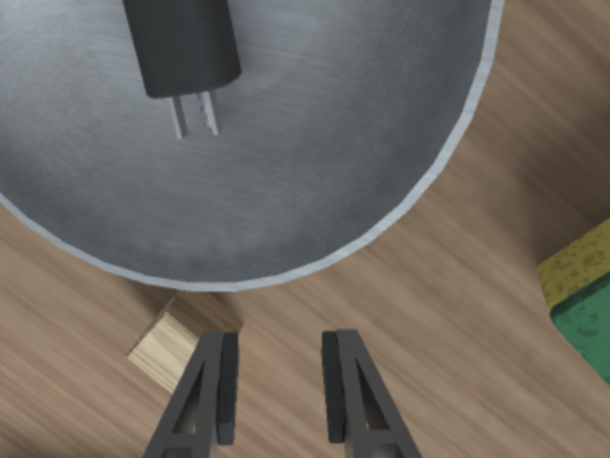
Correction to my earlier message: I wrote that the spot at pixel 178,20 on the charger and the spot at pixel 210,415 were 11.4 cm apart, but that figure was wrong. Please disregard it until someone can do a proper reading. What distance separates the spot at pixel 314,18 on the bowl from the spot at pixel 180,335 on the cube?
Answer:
12.5 cm
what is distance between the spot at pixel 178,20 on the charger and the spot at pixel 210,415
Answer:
13.9 cm
